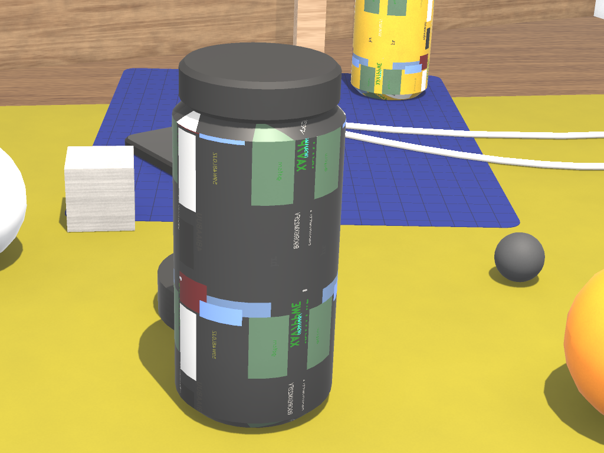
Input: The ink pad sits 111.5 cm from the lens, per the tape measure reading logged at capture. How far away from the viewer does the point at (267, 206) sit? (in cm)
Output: 39
